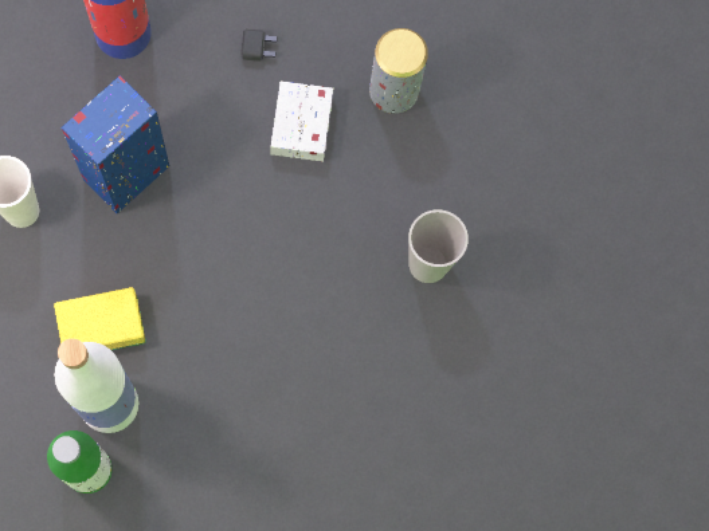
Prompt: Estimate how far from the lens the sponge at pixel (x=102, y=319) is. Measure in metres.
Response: 1.67 m

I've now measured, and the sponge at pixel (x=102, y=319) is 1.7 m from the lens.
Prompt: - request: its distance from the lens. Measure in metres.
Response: 1.7 m

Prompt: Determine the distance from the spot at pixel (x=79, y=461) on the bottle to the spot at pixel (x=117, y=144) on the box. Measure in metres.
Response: 0.39 m

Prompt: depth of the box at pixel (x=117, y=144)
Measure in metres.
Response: 1.59 m

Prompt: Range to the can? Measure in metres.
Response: 1.67 m

